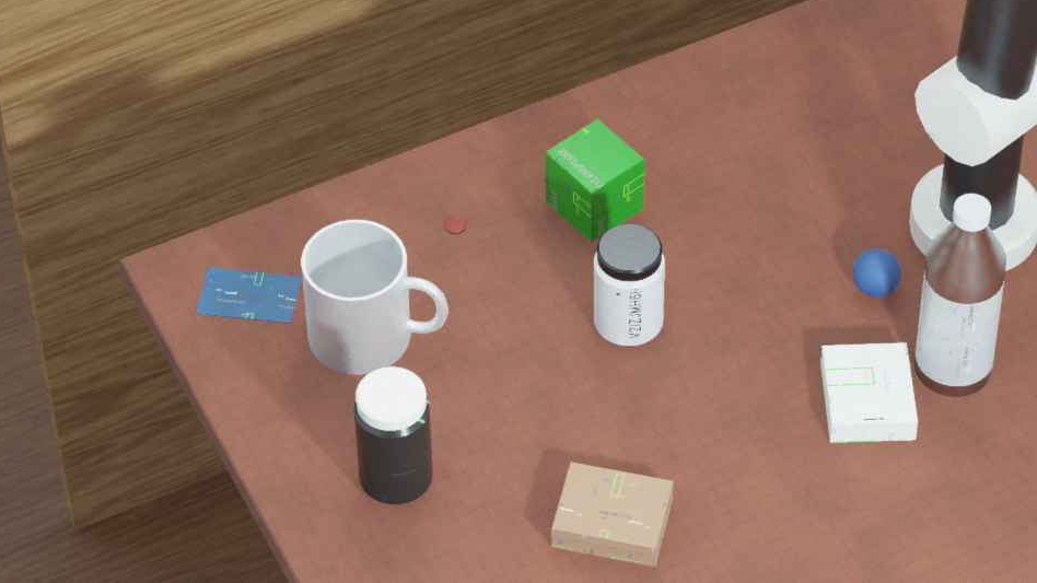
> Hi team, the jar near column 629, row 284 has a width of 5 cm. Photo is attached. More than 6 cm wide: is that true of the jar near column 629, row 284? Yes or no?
No.
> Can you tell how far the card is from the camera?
269 cm.
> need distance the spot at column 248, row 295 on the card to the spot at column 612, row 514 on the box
Straight line: 35 cm.
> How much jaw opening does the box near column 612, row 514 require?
8 cm wide.
